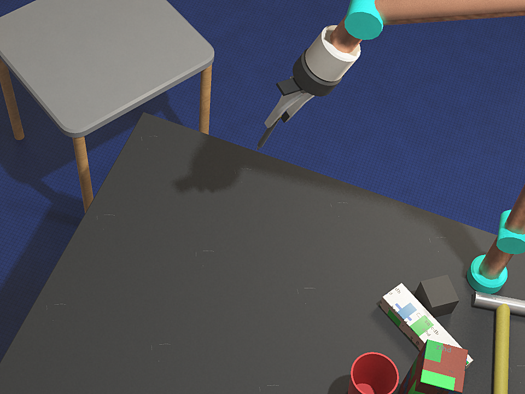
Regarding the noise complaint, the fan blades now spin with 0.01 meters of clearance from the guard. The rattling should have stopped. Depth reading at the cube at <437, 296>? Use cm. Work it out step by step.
Real size ≈ 6.5 cm
Endpoints: (421, 304), (454, 289)
Size in the image = √((454 - 421)² + (304 - 289)²) = 36 px
Focal length ≈ 890 px
Depth = focal length × real size / size in the image = 890 × 6.5 / 36 = 160.7 cm
